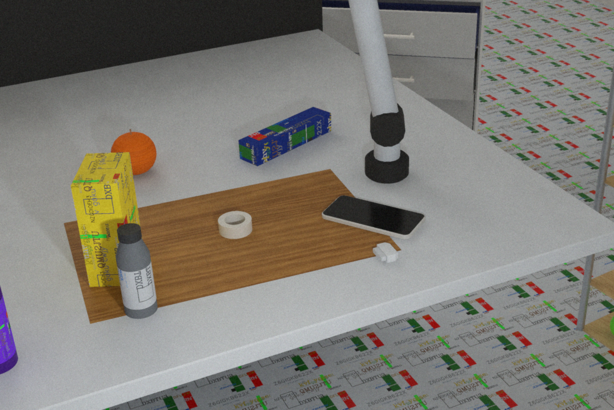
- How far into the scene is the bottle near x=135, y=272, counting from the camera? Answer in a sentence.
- It's 1147 millimeters away.
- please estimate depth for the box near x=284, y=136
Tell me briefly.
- Close to 1581 millimeters.
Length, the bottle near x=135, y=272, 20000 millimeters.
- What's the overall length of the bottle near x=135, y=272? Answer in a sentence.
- It looks closer to 131 millimeters, so I'd double-check that 20000 millimeters.
